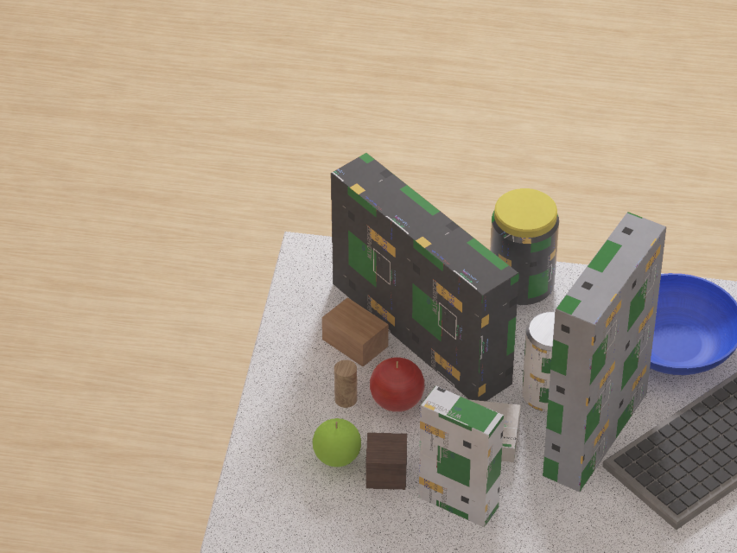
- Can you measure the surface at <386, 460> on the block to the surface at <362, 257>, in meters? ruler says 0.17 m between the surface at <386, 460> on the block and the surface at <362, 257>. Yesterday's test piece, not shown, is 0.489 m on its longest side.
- 0.17 meters
